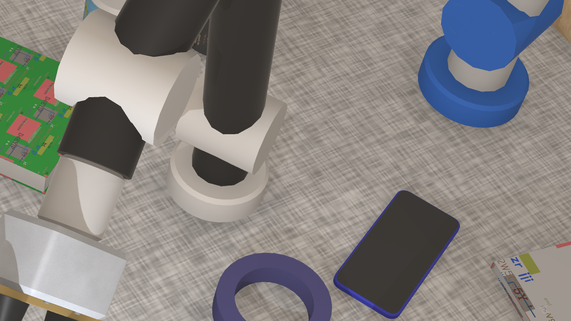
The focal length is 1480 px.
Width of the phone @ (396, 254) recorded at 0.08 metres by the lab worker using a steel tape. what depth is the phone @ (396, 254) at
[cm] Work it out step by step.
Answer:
Real size ≈ 8.0 cm (as stated)
Edges: (367, 232), (427, 274)
Size in pixels = √((427 − 367)² + (274 − 232)²) = 73 px
Distance from the camera = focal length × real size ÷ size in pixels = 1480 × 8.0 ÷ 73 = 162.2 cm
